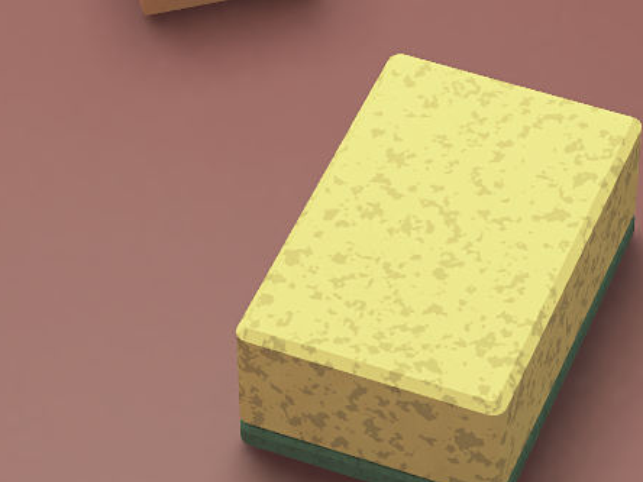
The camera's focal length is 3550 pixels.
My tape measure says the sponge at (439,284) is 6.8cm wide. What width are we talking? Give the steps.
True span = 6.8 cm (as stated)
No estimate is needed, so the answer is 6.8 cm.
